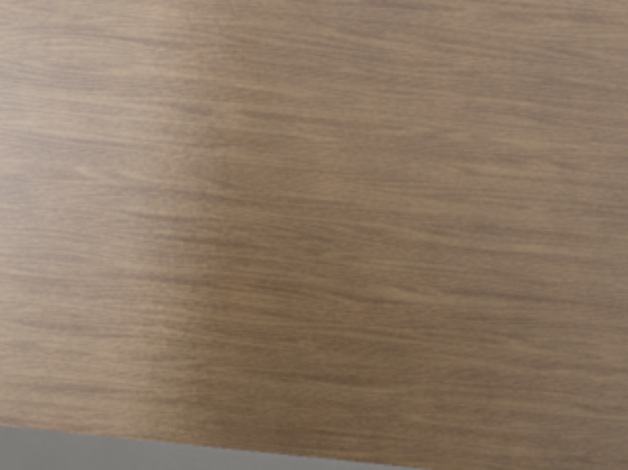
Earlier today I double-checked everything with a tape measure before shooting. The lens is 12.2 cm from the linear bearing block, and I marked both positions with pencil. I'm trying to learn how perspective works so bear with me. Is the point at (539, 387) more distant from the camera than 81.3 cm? yes
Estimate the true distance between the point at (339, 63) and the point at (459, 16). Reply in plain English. Roughly 13.8 cm.
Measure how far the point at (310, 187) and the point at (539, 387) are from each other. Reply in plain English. About 37.8 cm, straight-line.
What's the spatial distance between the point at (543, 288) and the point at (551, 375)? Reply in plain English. Looks like 11.3 cm.
